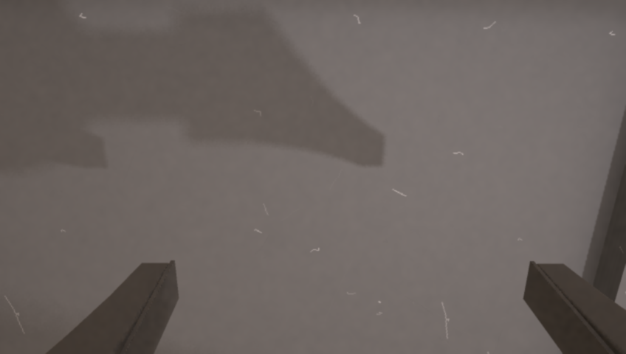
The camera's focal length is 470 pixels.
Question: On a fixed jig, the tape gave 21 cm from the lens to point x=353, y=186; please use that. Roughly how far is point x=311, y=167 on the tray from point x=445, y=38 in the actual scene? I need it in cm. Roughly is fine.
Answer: I get 8 cm.

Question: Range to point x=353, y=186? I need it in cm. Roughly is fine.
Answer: 21 cm, as you mentioned.

